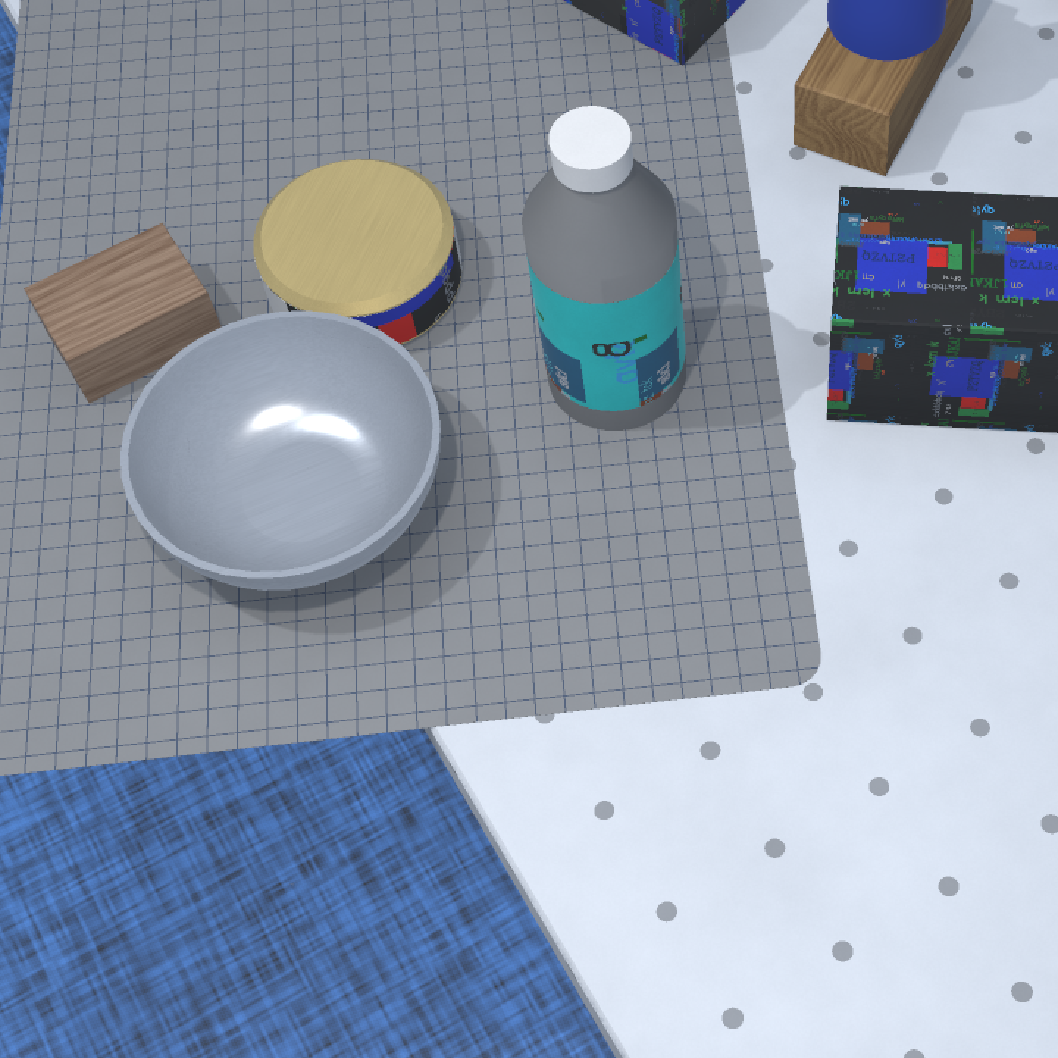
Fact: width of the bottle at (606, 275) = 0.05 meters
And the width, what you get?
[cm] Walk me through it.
Real size = 5.0 cm (from the question)
No estimate is needed, so the answer is 5.0 cm.
